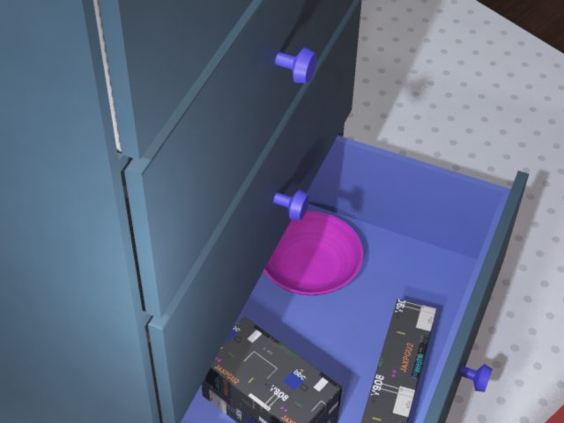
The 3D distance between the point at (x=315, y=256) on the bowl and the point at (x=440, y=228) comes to 5.7 in.
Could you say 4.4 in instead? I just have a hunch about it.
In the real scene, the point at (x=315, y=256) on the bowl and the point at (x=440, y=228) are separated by 5.7 in, point to point.
